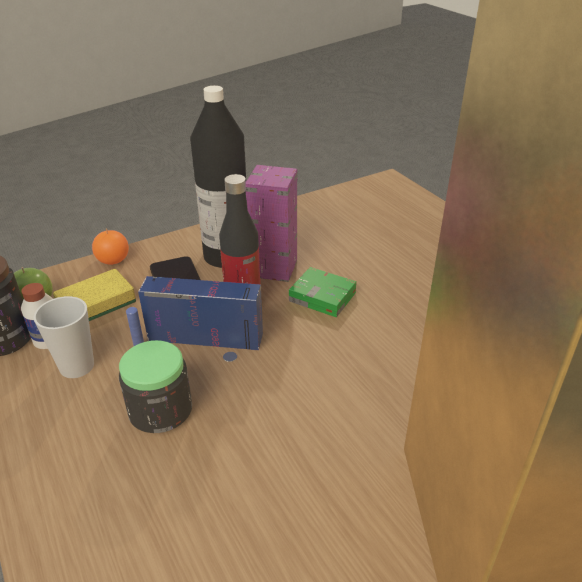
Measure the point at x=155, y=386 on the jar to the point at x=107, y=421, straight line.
0.12 m
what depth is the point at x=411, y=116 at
3.916 m
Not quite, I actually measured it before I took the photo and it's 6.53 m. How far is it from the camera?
6.53 m
